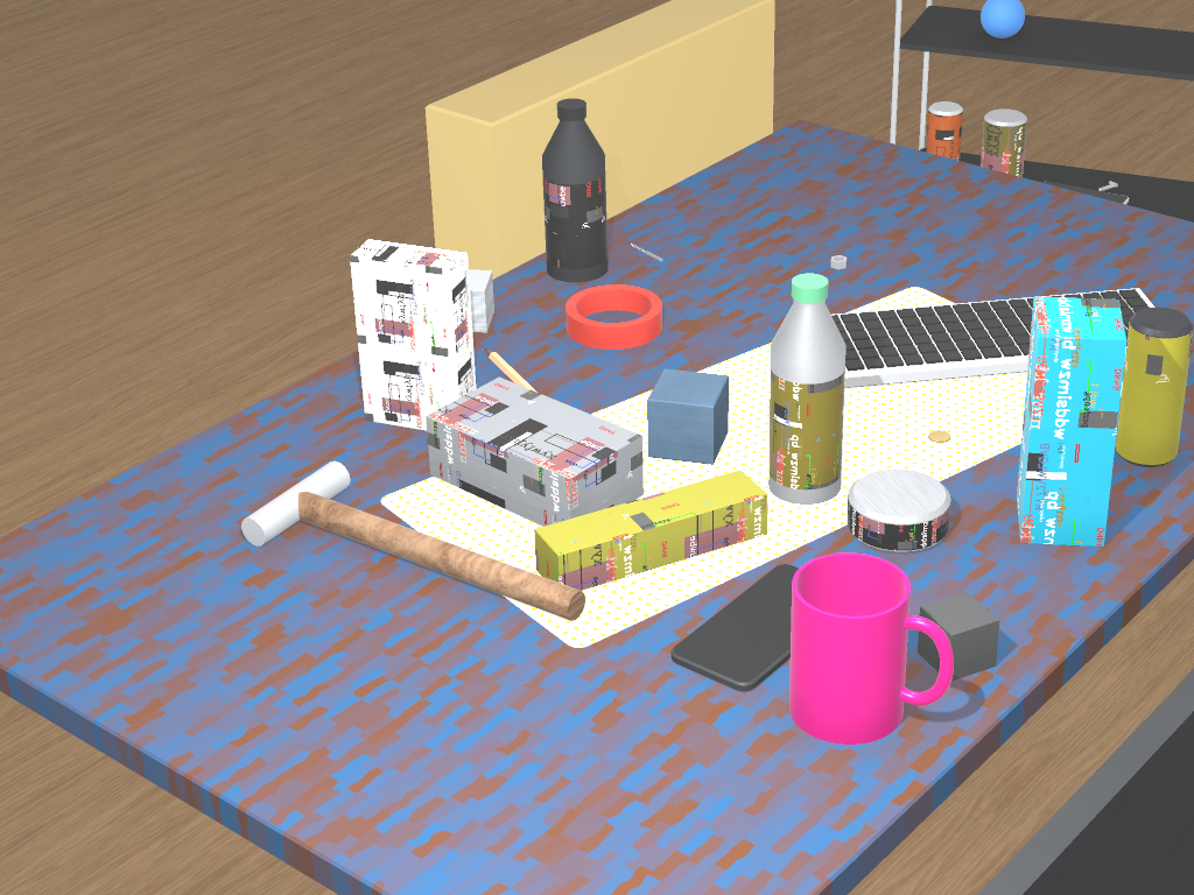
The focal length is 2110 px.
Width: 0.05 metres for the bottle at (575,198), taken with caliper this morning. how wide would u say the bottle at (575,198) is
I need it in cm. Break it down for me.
Actual size = 5.0 cm (as stated)
There's nothing to calculate: the width is 5.0 cm.
